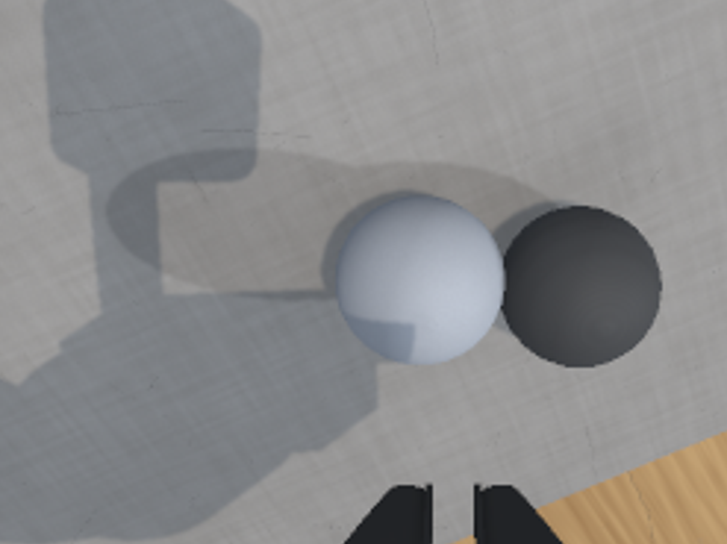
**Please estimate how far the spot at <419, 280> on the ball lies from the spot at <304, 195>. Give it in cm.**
roughly 4.7 centimetres

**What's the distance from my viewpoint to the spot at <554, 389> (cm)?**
roughly 25.5 centimetres

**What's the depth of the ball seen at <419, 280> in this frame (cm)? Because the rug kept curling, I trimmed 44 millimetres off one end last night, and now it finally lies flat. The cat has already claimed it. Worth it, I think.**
roughly 18.6 centimetres

